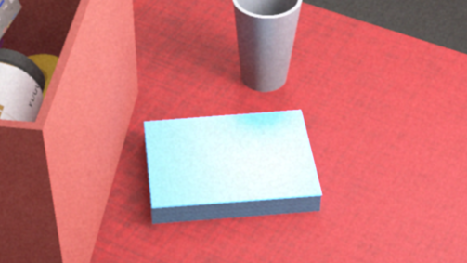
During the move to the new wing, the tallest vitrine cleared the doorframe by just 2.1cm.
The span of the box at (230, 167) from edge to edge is 15.2cm.
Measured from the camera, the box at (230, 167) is 99.2cm away.
